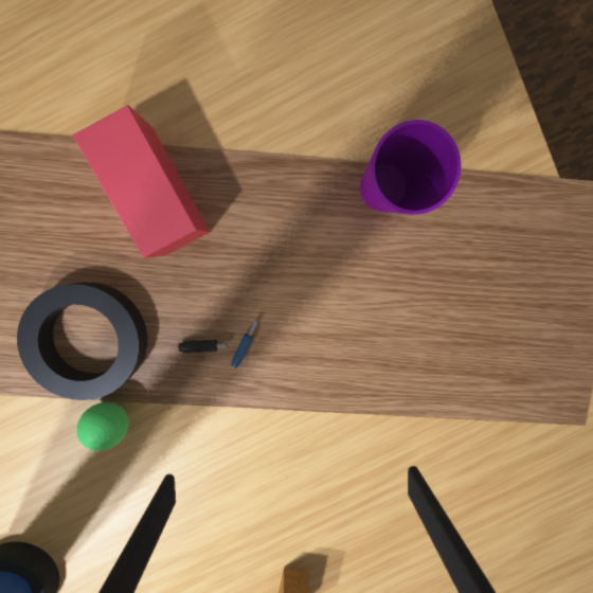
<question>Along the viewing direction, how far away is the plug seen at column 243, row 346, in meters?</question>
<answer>About 0.375 meters</answer>
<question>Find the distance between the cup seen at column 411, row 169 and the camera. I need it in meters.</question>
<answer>About 0.347 meters</answer>
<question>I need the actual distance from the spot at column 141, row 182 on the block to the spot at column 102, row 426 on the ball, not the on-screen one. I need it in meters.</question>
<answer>About 0.228 meters</answer>
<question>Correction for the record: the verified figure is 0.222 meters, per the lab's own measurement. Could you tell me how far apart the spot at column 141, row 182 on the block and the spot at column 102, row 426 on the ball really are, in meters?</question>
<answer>0.222 meters</answer>
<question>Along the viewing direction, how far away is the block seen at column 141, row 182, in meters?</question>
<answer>About 0.295 meters</answer>
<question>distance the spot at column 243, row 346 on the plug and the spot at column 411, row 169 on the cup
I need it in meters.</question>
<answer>About 0.231 meters</answer>
